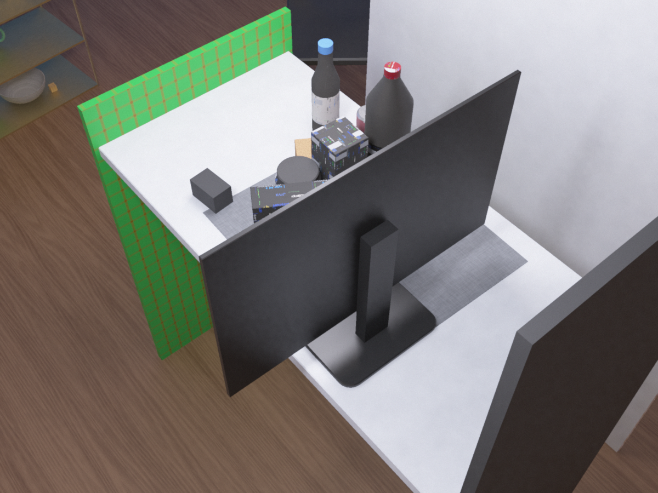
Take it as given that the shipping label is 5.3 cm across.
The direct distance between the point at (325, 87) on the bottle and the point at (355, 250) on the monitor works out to 53 cm.
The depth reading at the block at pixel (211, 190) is 155 cm.
